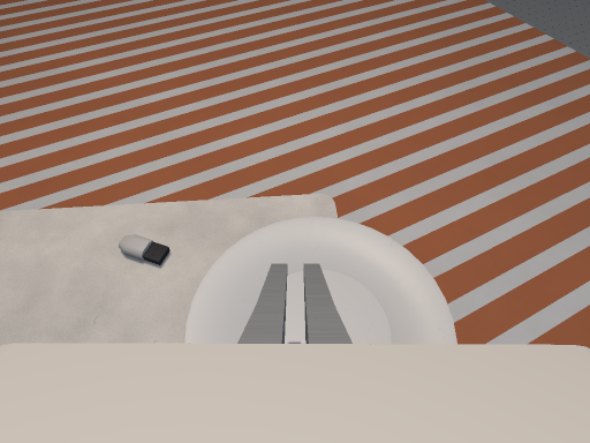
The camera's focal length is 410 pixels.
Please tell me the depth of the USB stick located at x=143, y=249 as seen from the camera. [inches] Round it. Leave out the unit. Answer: 10
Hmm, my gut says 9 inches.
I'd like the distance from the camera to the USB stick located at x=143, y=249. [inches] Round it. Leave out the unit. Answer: 10
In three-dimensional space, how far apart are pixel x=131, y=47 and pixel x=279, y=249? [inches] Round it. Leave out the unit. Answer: 12
